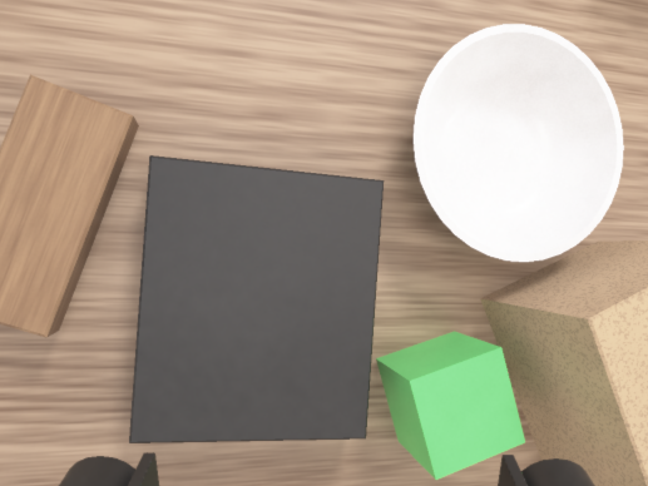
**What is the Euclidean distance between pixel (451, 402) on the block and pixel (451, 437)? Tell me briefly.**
Around 1.3 cm, point to point.

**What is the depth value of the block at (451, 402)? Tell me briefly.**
Depth: 18.7 cm.

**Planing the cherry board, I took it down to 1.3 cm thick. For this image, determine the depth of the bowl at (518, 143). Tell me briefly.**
Looks like 23.1 cm.

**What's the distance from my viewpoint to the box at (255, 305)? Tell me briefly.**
About 18.6 cm.

